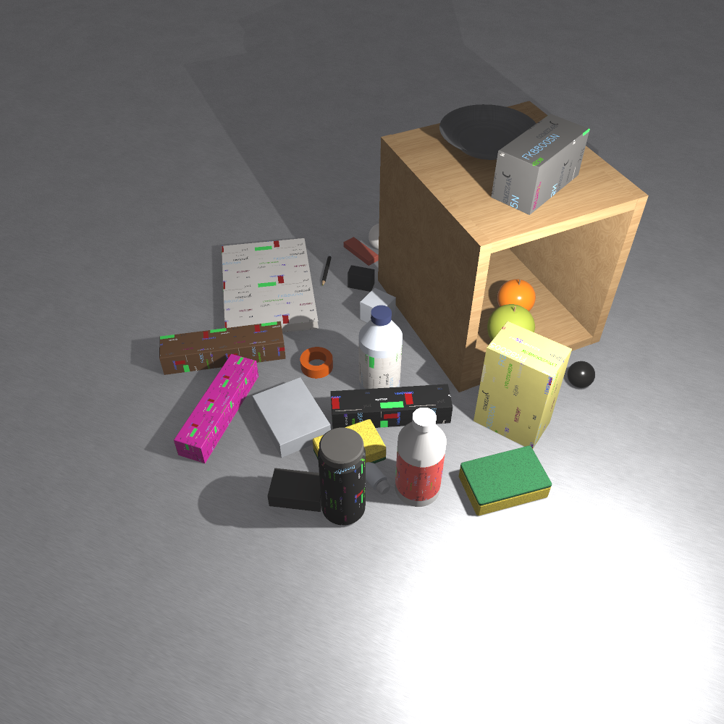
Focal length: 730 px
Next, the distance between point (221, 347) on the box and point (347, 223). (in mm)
433 millimetres
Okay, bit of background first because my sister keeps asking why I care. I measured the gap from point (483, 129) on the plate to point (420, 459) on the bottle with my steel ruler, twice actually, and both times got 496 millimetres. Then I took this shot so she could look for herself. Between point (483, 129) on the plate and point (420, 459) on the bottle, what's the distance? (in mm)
496 millimetres
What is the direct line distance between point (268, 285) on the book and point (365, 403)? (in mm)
310 millimetres
